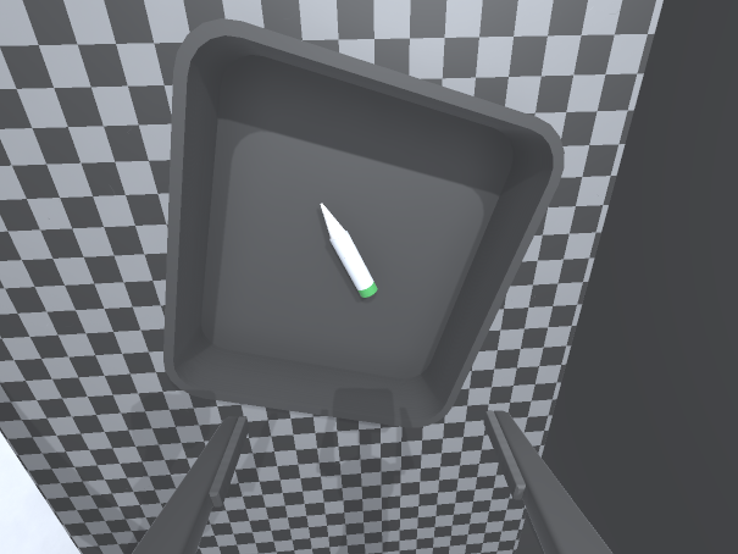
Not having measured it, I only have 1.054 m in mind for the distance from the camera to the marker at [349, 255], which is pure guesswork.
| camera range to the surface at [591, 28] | 0.264 m |
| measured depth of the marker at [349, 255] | 0.303 m |
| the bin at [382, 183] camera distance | 0.297 m |
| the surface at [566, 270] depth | 0.349 m |
